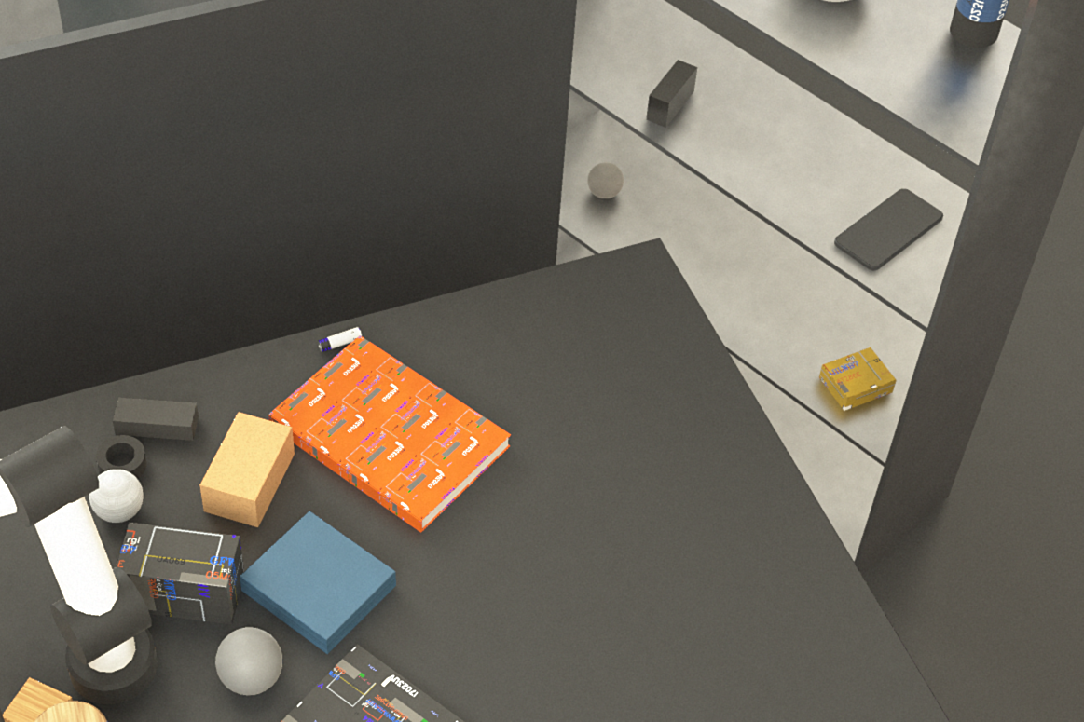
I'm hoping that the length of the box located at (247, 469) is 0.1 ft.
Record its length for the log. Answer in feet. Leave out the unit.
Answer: 0.4
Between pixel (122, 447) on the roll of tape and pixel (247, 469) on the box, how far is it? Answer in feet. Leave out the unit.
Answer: 0.5
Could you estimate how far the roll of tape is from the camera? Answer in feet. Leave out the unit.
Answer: 6.8
